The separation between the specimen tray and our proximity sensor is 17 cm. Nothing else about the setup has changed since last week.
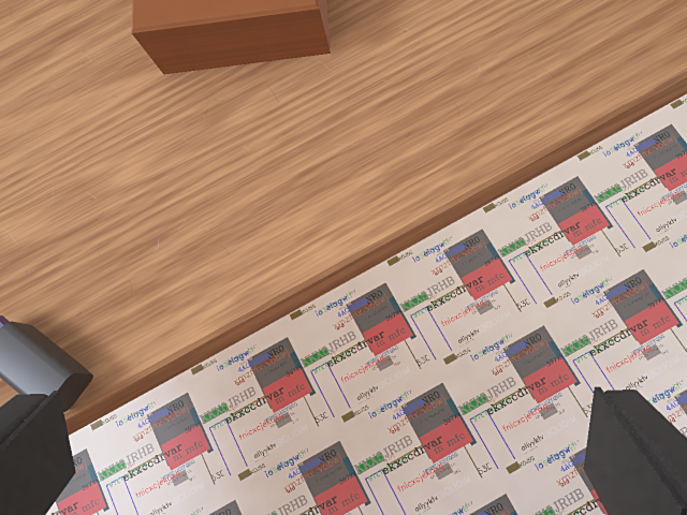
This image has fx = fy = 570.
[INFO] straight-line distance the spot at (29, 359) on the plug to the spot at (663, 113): 100 cm
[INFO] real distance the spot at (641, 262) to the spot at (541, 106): 75 cm
